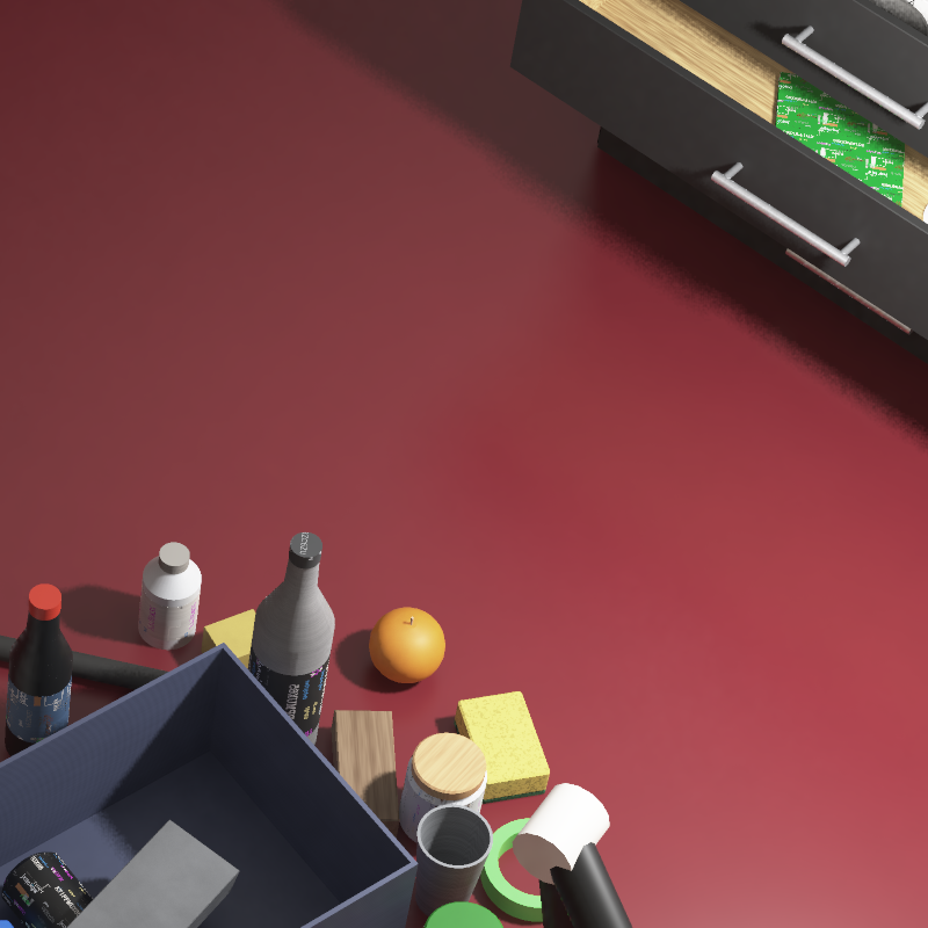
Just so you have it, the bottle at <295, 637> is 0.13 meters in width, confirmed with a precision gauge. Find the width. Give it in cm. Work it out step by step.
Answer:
True size = 13.0 cm (given)
No estimate is needed, so the answer is 13.0 cm.
